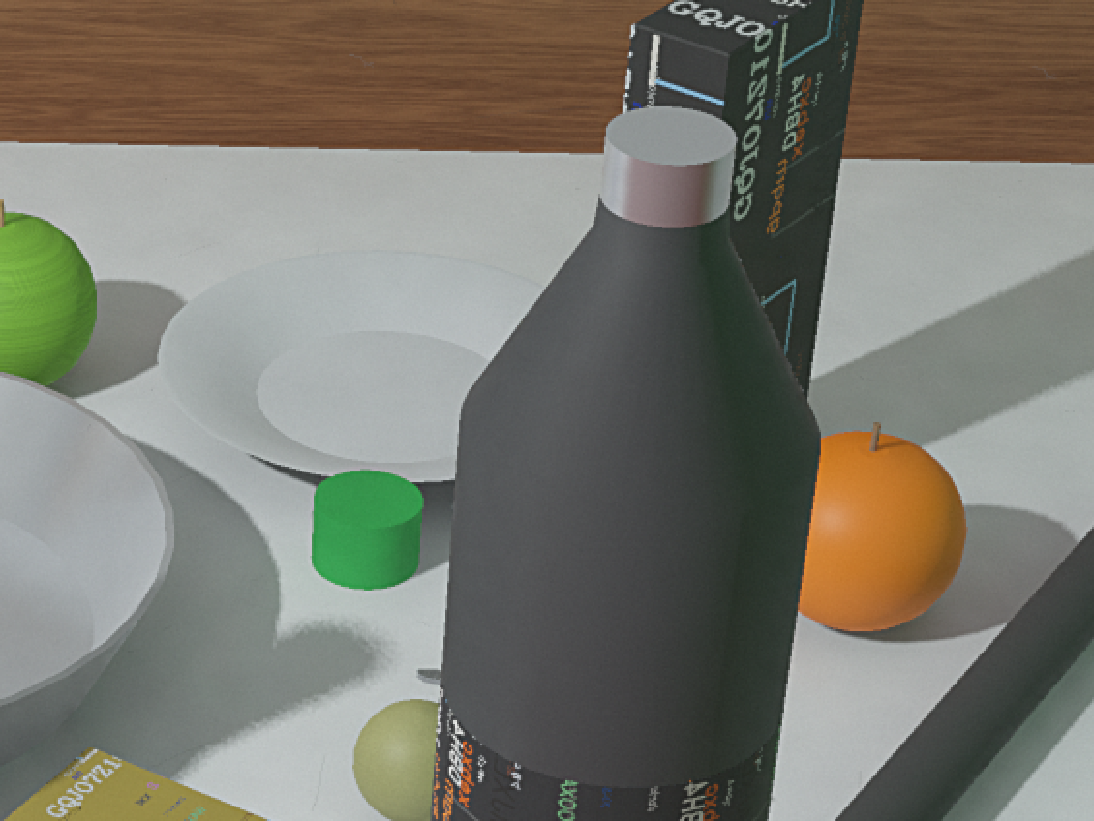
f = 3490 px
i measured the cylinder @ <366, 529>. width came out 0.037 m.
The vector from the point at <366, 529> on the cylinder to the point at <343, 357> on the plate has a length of 0.157 m.
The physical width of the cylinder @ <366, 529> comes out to 0.037 m.
